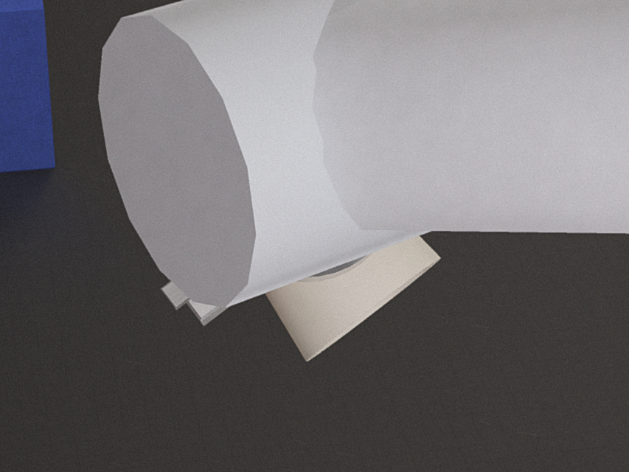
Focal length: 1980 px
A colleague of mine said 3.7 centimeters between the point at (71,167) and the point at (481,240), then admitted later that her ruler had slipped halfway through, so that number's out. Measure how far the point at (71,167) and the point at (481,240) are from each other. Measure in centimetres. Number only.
59.4
